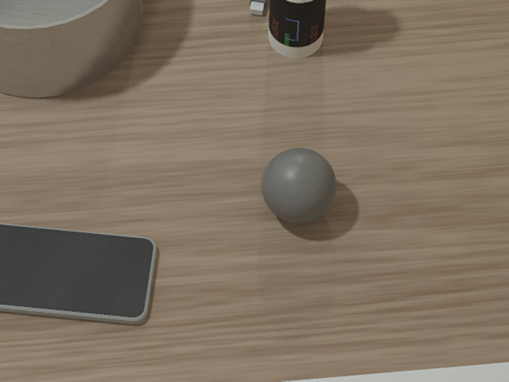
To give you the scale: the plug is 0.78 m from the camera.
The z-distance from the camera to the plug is 0.78 m.
